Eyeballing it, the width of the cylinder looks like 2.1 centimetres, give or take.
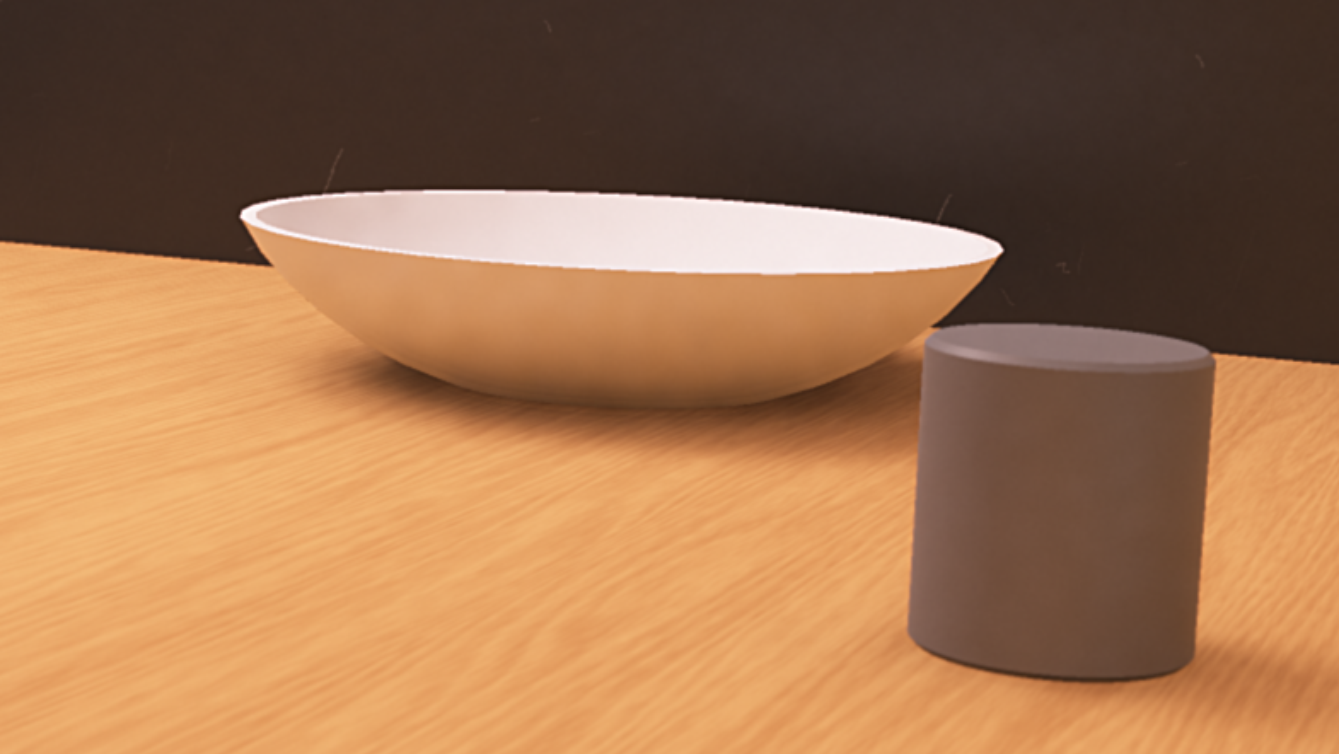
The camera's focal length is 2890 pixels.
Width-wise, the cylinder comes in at 3.8 centimetres.
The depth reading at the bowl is 55.3 centimetres.
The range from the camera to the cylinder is 37.9 centimetres.
